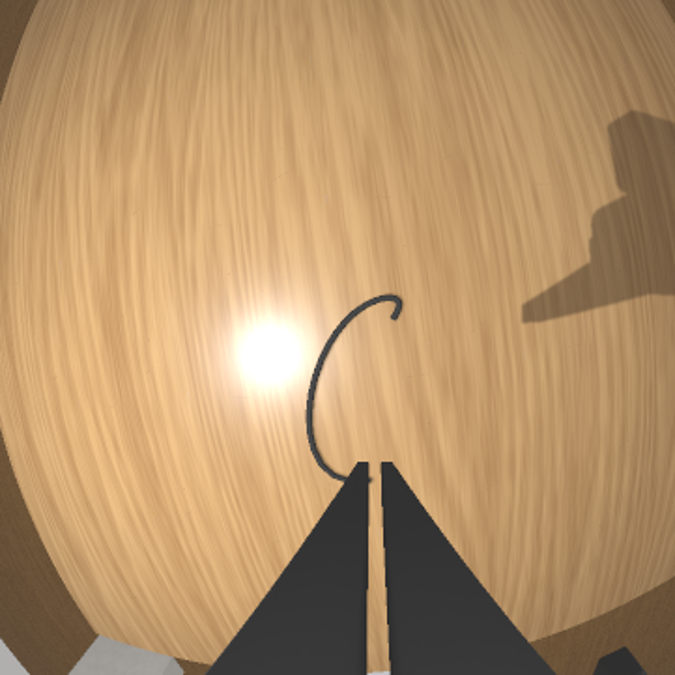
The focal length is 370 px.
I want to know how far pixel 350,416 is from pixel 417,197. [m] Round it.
0.21 metres
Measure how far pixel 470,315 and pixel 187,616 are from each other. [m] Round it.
0.55 metres
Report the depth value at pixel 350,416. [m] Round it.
0.34 metres
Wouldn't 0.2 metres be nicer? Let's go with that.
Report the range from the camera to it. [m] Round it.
0.34 metres
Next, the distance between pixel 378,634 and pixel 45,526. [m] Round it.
0.52 metres
